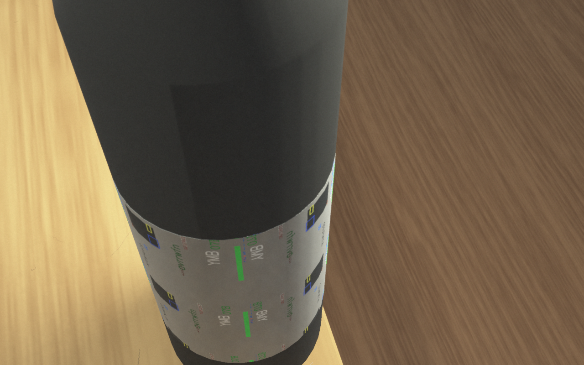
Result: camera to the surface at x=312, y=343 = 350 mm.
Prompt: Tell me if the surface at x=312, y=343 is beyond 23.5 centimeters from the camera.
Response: yes

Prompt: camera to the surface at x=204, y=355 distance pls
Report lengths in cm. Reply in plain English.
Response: 31.5 centimeters from the camera.

